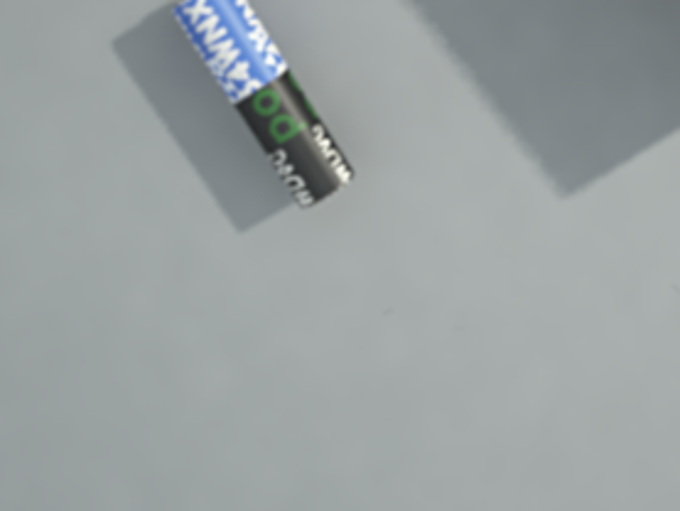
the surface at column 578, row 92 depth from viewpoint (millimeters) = 252
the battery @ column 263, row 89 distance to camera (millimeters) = 235
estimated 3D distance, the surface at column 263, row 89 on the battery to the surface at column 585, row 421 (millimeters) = 148
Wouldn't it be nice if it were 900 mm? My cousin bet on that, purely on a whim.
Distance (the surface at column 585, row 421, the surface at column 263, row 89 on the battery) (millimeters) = 148
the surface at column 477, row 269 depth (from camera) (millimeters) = 269
